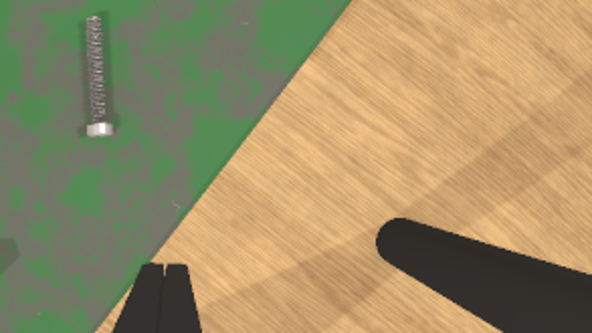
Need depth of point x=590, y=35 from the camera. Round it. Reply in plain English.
The distance between the lens and point x=590, y=35 is 1.23 m.

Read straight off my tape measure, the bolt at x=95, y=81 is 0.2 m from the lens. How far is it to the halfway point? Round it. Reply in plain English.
Going by the figure you gave, it's 0.1 m.

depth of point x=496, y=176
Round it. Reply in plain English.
The camera sees point x=496, y=176 at a depth of 1.11 m.

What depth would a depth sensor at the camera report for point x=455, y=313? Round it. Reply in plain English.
The distance between the lens and point x=455, y=313 is 1.11 m.

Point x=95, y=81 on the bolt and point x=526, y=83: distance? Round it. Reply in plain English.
The vector from point x=95, y=81 on the bolt to point x=526, y=83 has a length of 1.05 m.

